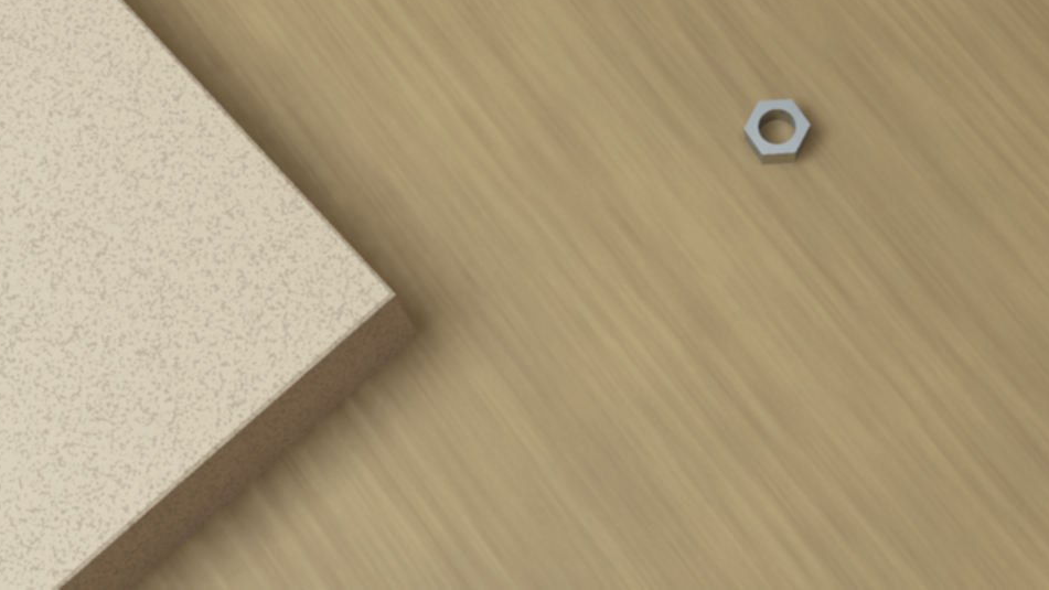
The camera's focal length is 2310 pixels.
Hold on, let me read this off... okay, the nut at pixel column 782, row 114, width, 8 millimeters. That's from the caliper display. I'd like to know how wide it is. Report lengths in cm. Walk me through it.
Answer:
True span = 0.8 cm (given)
There's nothing to calculate: the width is 0.8 cm.
